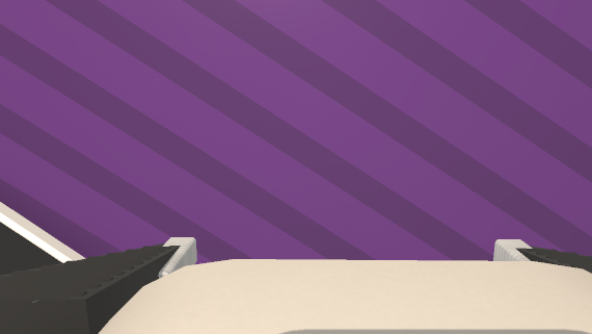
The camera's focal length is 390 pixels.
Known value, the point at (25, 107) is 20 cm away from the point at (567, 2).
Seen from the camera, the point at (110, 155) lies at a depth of 15 cm.
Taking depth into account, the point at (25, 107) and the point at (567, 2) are 20 cm apart.
